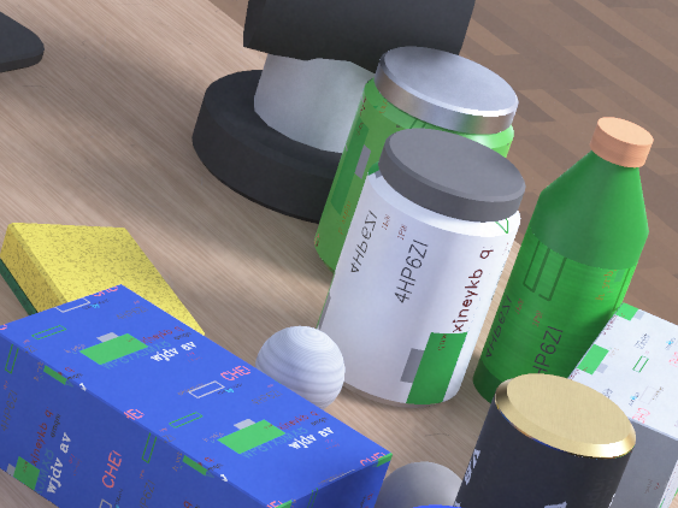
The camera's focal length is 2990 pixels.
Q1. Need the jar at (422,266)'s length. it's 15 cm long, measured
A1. 15 cm.

